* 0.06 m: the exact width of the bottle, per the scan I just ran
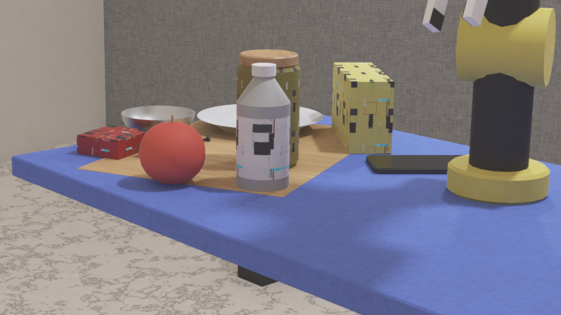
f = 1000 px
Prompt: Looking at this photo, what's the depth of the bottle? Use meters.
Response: Roughly 1.1 m.

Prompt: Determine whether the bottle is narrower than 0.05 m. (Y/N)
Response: N.

